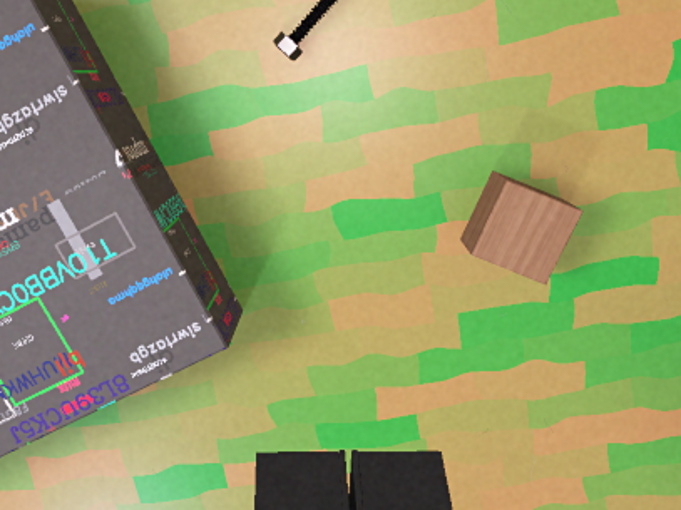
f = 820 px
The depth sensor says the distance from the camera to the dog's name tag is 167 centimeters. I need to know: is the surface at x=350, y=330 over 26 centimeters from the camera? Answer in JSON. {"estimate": true}
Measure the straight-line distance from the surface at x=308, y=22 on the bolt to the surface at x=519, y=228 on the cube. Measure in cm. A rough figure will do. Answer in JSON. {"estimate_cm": 10}
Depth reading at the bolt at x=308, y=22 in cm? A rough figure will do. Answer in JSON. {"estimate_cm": 30}
